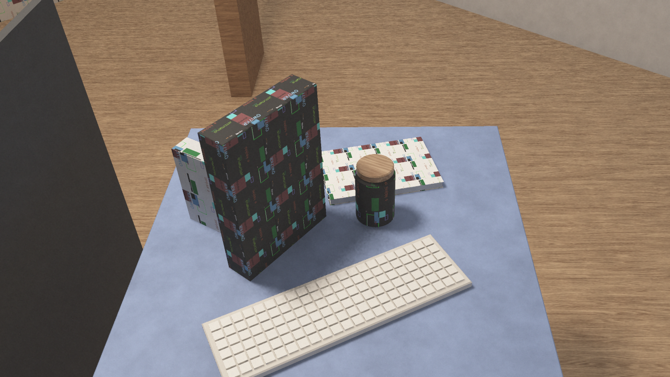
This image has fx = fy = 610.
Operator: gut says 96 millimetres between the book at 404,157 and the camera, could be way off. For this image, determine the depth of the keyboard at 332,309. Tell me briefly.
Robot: Roughly 990 millimetres.
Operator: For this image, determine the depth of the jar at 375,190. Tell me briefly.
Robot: Depth: 1086 millimetres.
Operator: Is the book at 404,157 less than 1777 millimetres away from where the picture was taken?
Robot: Yes
